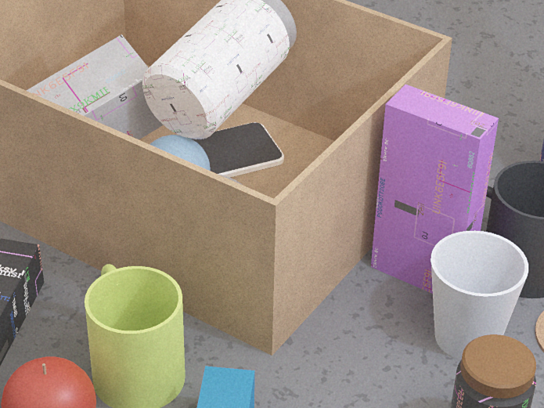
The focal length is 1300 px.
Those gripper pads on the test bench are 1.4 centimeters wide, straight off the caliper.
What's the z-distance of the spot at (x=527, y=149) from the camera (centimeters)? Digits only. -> 136.6
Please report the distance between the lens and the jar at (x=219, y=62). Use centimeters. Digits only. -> 116.4
